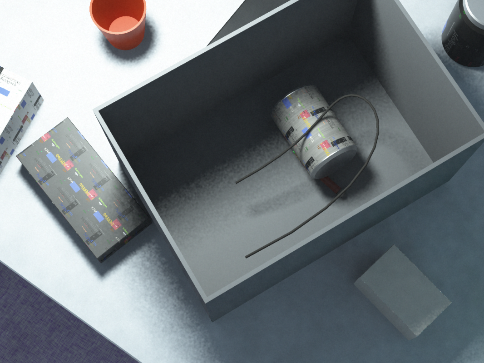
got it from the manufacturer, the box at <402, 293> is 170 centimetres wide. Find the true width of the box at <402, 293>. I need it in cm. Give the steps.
170 centimetres can't be right, so I'll go by the picture.
Distance from the camera ≈ 114.2 cm
Opposite edges: (373, 264), (431, 322)
Size in pixels = √((431 − 373)² + (322 − 264)²) = 82 px
Focal length ≈ 900 px
Actual size = distance from the camera × size in pixels ÷ focal length = 114.2 × 82 ÷ 900 = 10.4 cm
